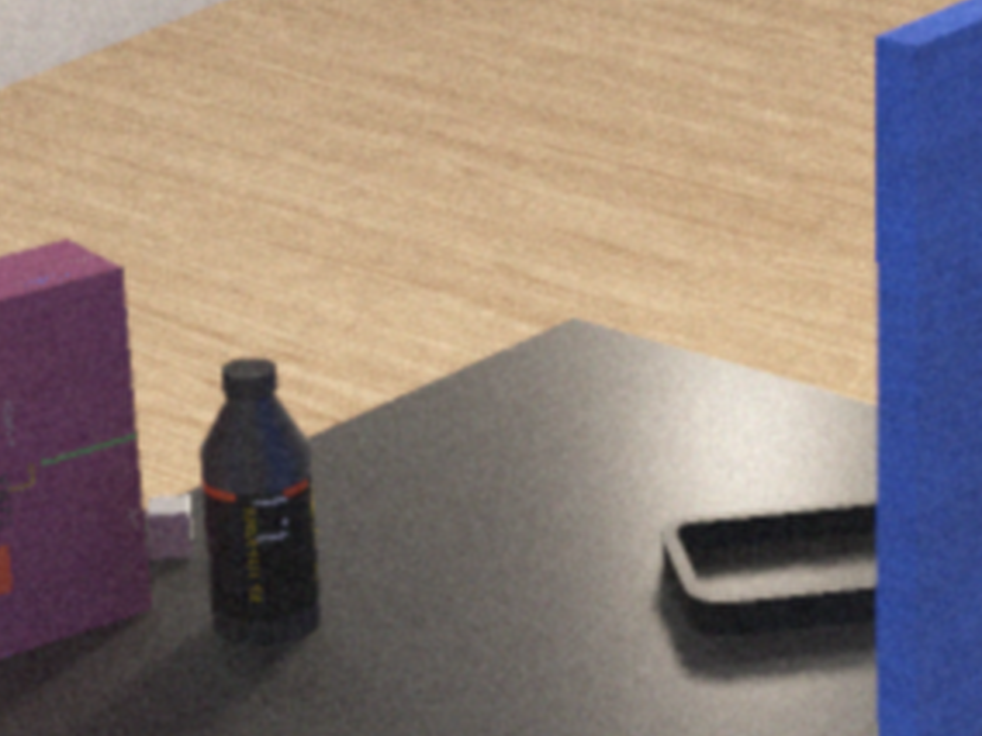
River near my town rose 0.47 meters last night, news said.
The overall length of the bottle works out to 0.16 meters.
